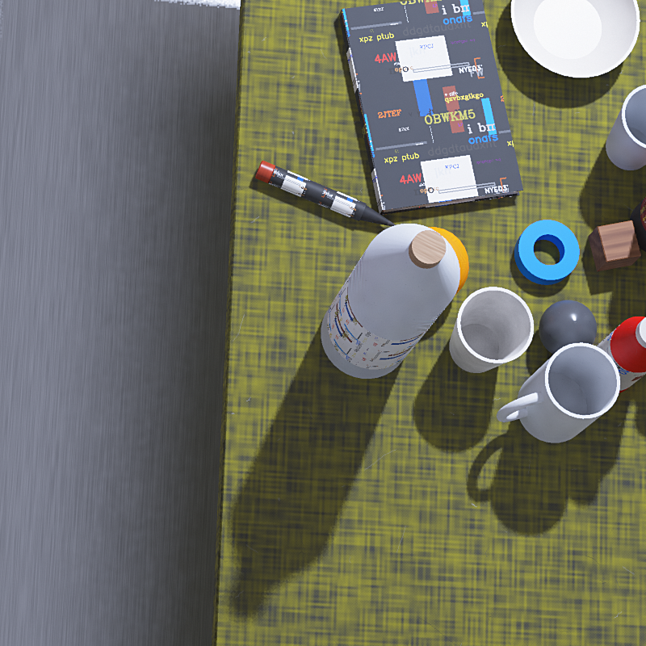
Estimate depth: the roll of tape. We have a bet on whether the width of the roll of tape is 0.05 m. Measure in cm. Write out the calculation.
Physical size ≈ 6.7 cm
Edges: (523, 275), (569, 229)
Apparent size = sqrt((569 - 523)^2 + (275 - 229)^2) = 65 px
Focal length ≈ 2520 px
Distance = focal length * physical size / apparent size = 2520 * 6.7 / 65 = 259.8 cm
